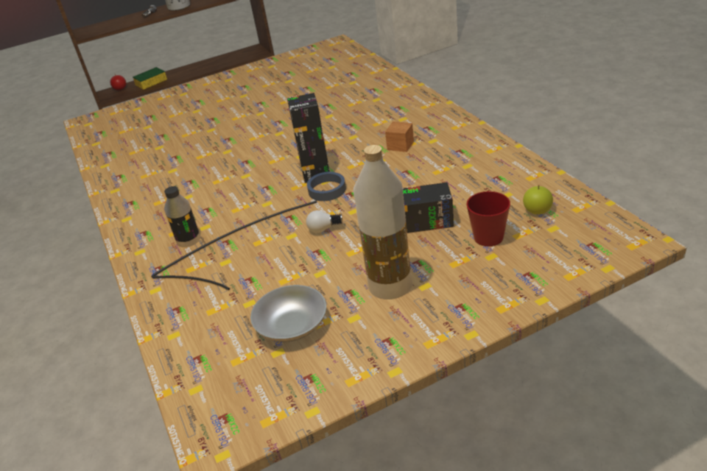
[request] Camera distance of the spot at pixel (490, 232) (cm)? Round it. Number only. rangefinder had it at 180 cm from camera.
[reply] 180
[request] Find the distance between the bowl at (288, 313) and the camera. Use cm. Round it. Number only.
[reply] 172
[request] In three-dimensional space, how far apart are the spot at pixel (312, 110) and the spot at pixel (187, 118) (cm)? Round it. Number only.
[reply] 86
